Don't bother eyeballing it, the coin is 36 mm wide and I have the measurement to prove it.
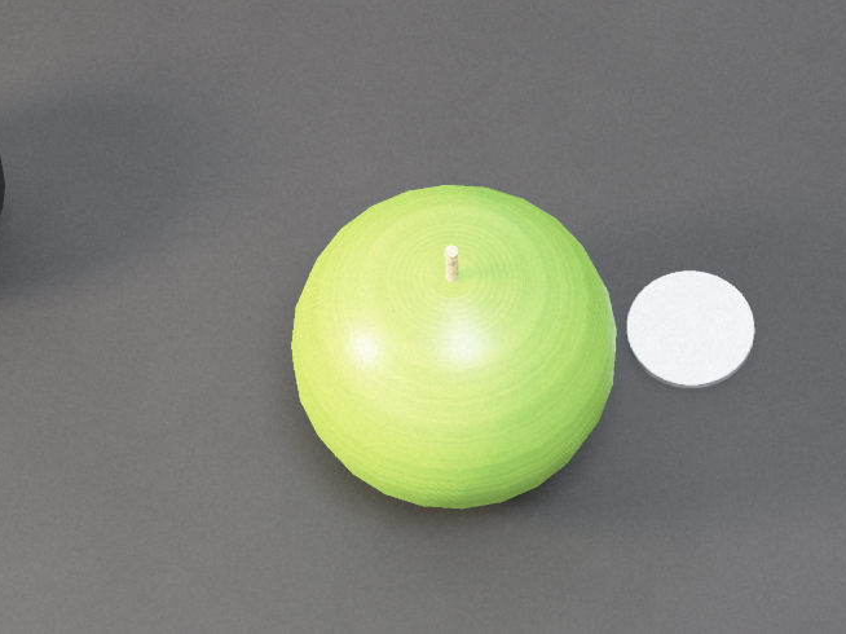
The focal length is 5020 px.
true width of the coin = 36 mm
